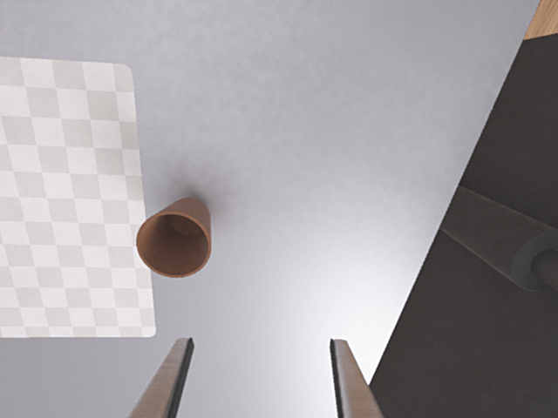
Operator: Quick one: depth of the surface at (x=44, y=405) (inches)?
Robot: 19
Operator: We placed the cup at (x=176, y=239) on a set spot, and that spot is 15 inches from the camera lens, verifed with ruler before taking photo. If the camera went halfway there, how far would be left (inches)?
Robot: 7.5
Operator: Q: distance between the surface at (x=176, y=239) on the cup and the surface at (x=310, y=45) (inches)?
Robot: 10.3
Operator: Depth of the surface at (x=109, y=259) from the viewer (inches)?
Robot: 15.8
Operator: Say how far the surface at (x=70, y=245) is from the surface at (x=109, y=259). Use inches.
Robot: 1.9
